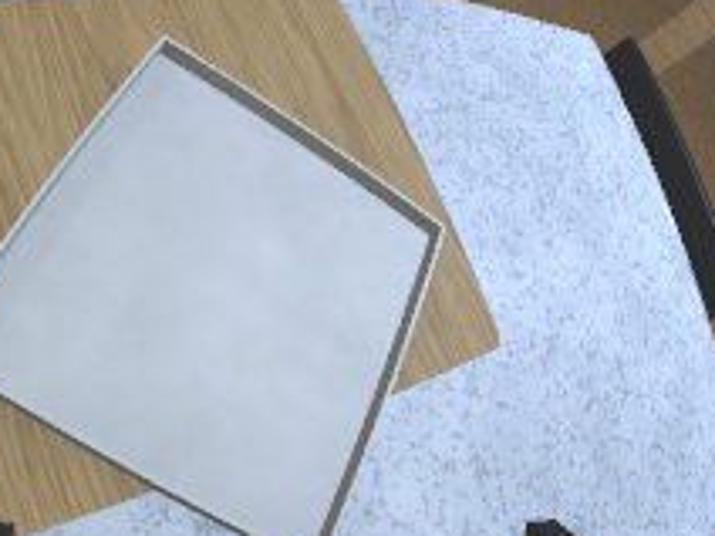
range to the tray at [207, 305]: 373mm.
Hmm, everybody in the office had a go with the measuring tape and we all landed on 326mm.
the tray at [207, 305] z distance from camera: 326mm.
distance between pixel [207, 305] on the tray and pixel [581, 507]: 290mm.
